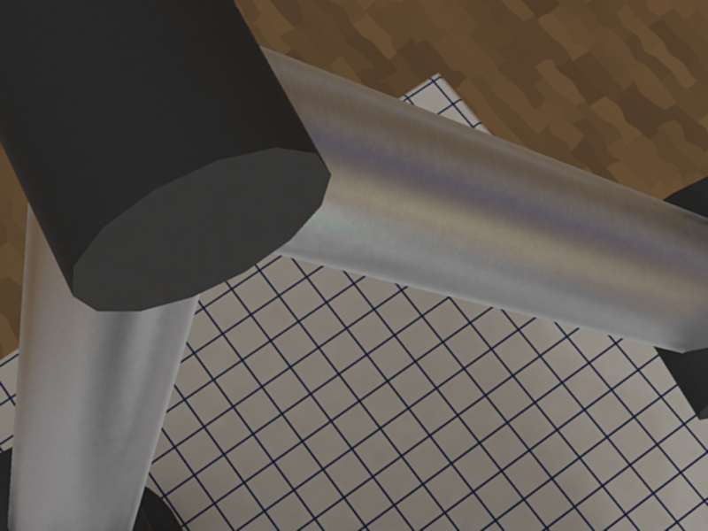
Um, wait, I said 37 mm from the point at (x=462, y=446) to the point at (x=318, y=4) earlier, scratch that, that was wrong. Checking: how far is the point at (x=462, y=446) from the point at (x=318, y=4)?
951 mm

